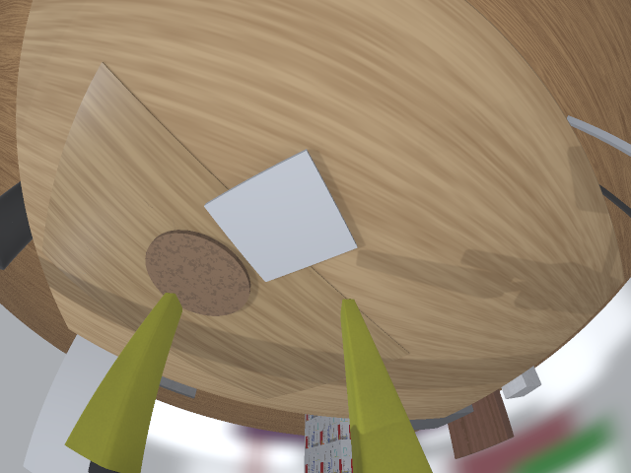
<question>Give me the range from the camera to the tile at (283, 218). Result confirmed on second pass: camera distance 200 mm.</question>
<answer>200 mm</answer>
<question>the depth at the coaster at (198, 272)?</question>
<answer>234 mm</answer>
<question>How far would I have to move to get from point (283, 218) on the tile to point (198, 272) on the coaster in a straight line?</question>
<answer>107 mm</answer>
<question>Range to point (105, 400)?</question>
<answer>73 mm</answer>
